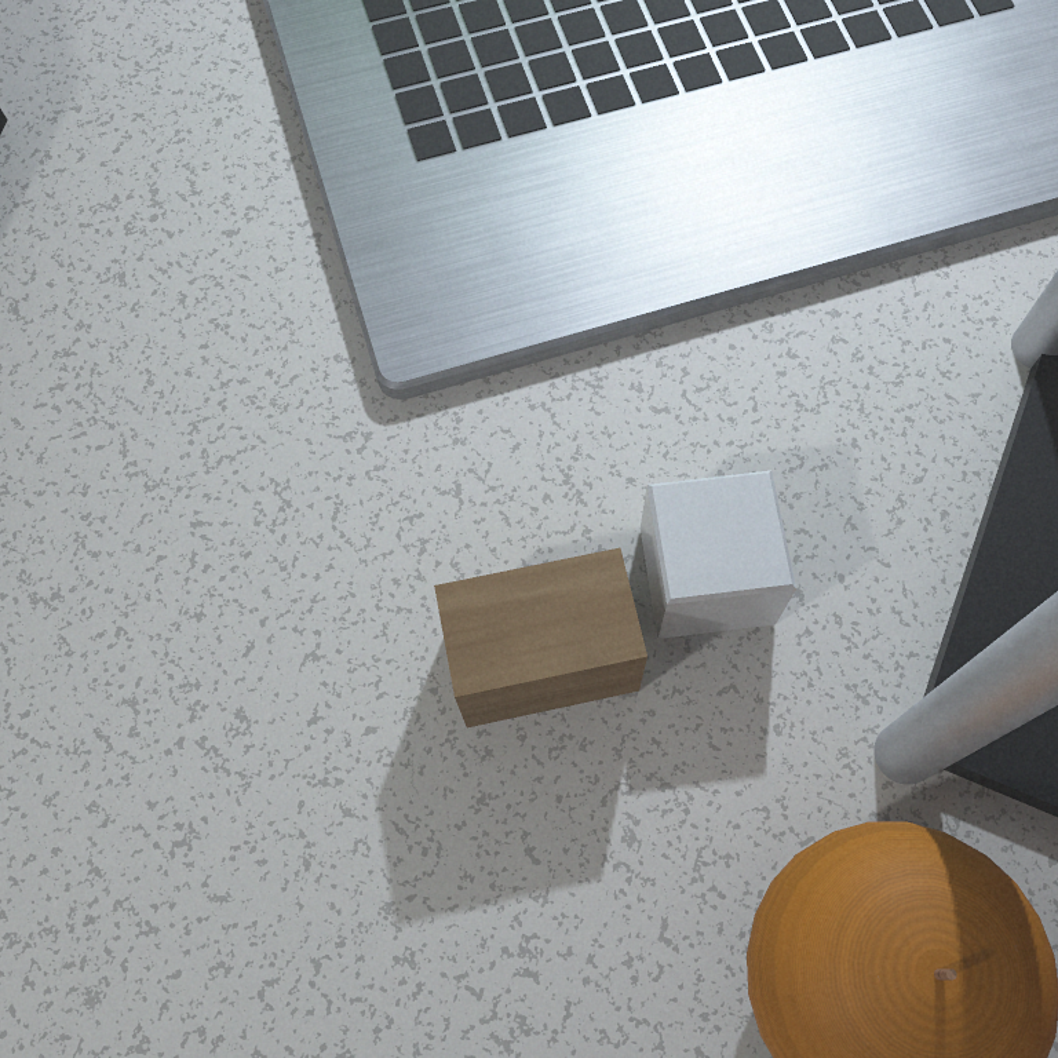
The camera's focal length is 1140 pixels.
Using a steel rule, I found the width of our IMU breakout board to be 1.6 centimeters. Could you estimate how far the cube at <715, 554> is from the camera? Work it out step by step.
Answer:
Actual size: about 4.5 cm
Opposite edges: (647, 562), (785, 545)
Apparent size = sqrt((785 - 647)^2 + (562 - 545)^2) = 139 px
Depth = focal length * actual size / apparent size = 1140 * 4.5 / 139 = 36.9 cm
